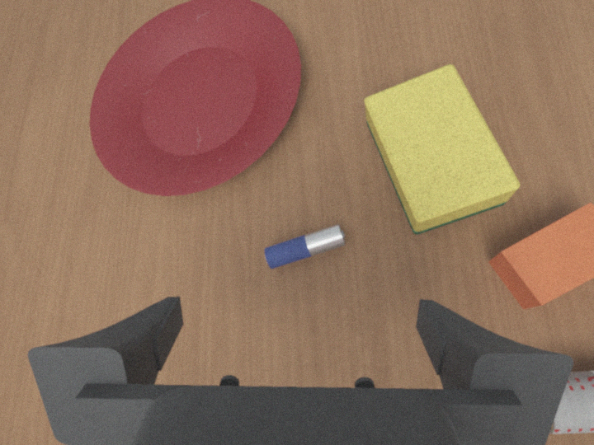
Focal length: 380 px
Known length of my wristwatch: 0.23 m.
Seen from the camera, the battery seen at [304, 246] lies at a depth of 0.23 m.
